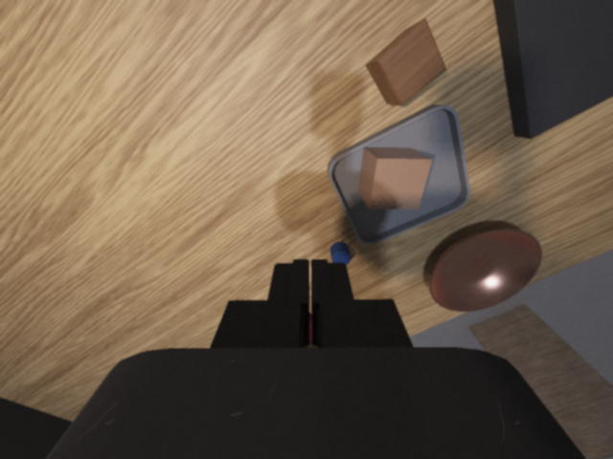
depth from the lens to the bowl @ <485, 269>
Approx. 13.3 in.

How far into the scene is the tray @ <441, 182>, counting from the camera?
Approx. 10.6 in.

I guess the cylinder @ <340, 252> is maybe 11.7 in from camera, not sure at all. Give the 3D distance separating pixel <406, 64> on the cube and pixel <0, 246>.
Approx. 19.4 in.

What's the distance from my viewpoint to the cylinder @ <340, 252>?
Approx. 11.4 in.

